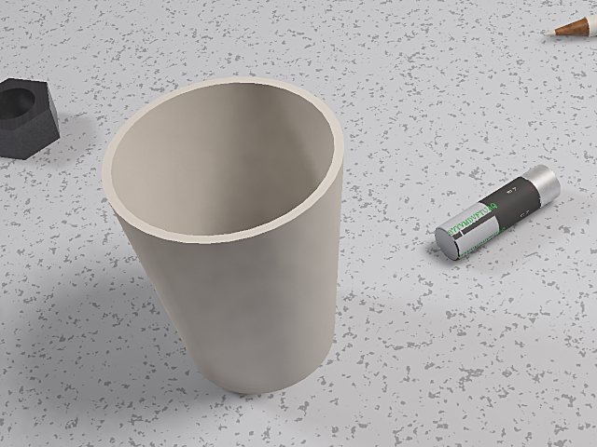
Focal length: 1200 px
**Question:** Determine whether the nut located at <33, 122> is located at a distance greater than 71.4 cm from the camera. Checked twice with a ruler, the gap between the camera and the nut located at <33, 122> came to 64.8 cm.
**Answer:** No.

